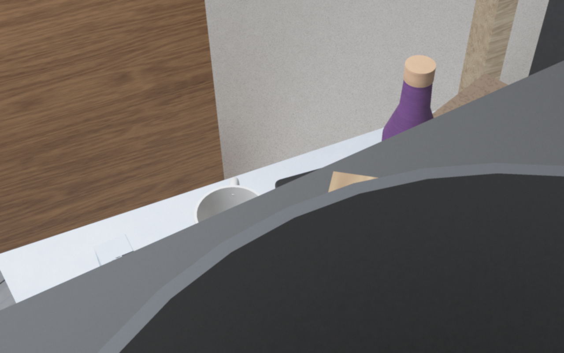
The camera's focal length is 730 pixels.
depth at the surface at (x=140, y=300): 0.243m
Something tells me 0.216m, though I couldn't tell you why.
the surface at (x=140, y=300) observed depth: 0.243m
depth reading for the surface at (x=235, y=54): 2.495m
